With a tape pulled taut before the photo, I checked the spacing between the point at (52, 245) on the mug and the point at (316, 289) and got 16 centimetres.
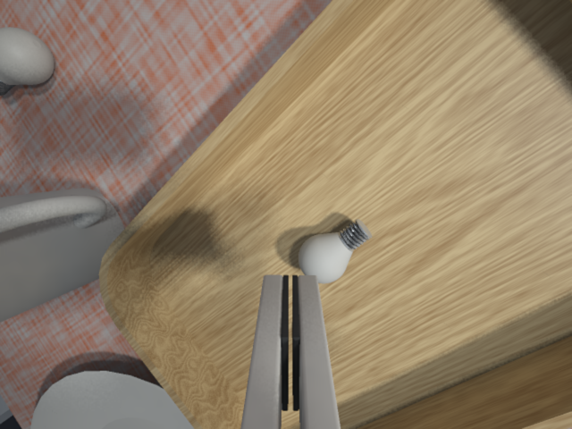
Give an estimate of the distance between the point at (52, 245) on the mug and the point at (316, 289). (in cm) It comes to 16 centimetres.
